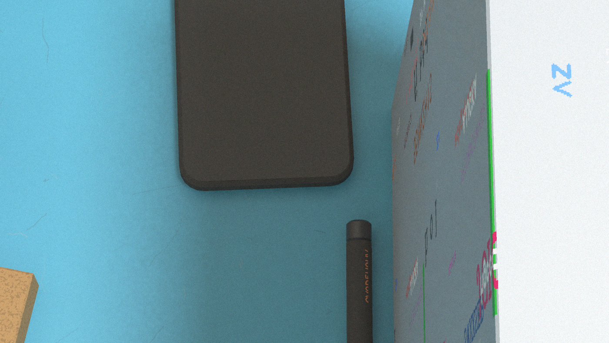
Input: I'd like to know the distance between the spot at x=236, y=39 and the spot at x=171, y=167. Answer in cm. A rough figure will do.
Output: 6 cm
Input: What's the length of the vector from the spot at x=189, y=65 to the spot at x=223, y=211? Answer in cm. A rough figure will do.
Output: 6 cm
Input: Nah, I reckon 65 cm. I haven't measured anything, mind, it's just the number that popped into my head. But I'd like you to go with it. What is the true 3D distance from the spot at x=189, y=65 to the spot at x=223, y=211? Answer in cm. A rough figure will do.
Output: 6 cm
